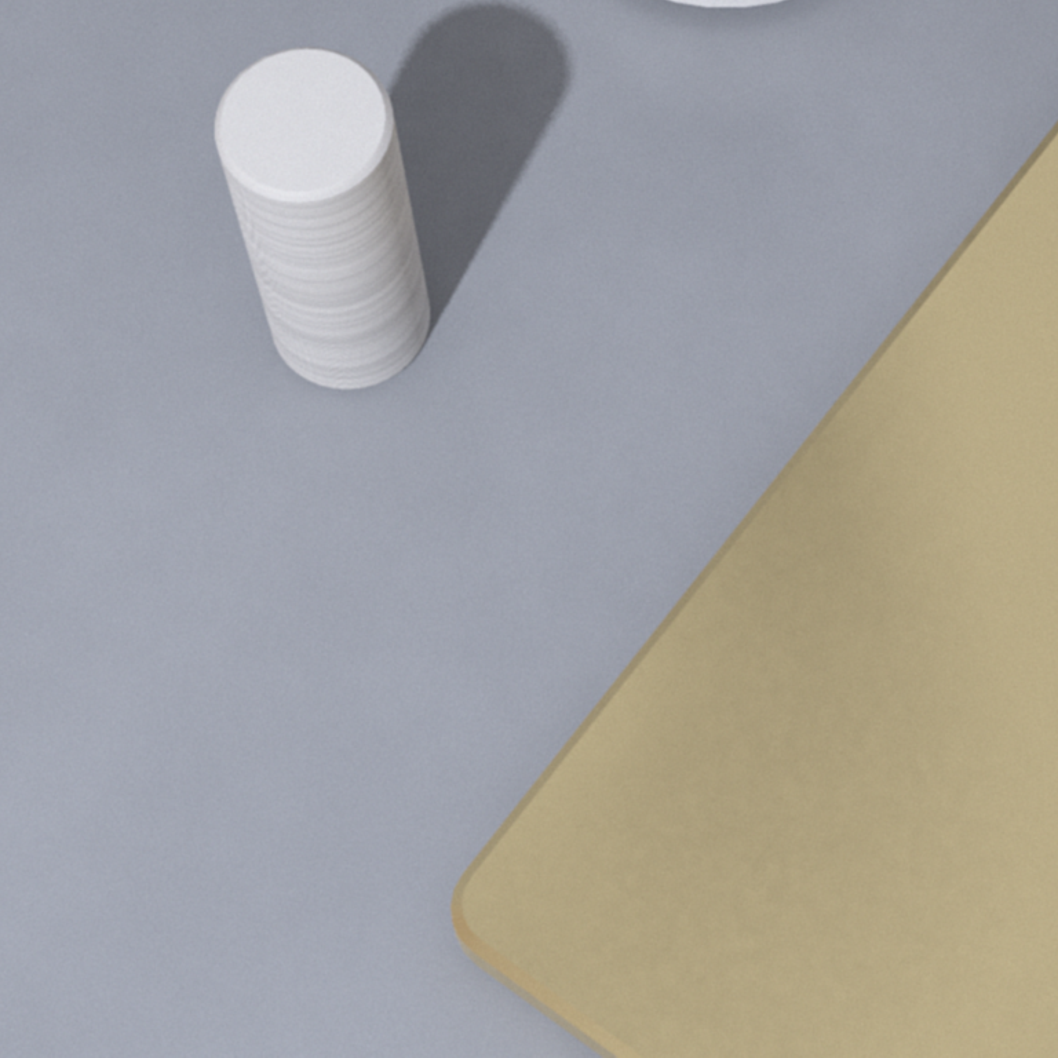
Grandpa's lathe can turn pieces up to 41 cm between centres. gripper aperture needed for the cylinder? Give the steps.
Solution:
Distance ≈ 52.1 cm
Endpoints: (244, 238), (408, 197)
Size in pixels = √((408 - 244)² + (238 - 197)²) = 169 px
Focal length ≈ 3210 px
Physical size = distance × size in pixels / focal length = 52.1 × 169 / 3210 = 2.7 cm
